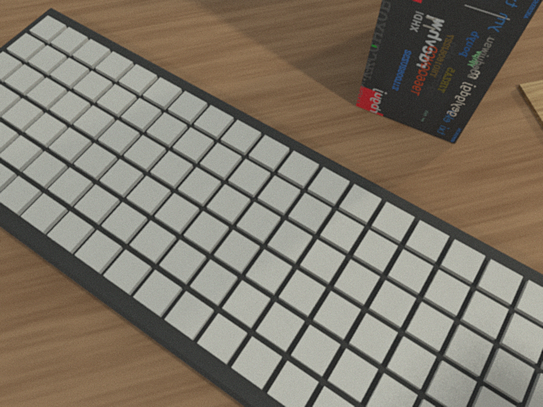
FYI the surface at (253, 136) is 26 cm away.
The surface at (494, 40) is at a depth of 21.3 cm.
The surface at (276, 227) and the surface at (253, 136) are 5.6 cm apart.
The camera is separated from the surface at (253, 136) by 26 cm.
